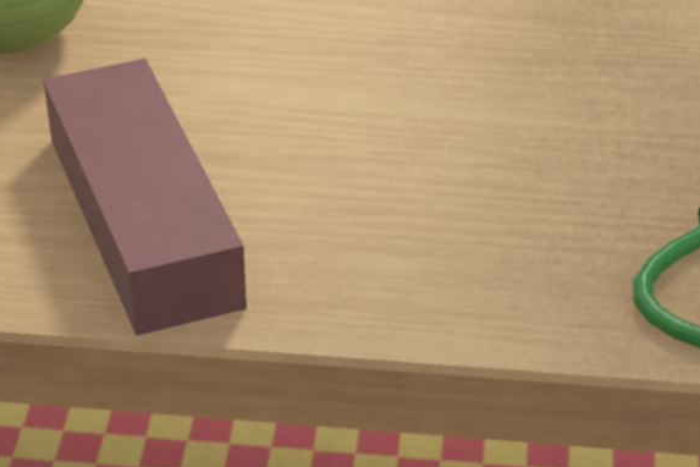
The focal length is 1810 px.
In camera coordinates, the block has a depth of 0.539 metres.
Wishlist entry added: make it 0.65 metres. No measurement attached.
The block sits 0.539 metres from the camera.
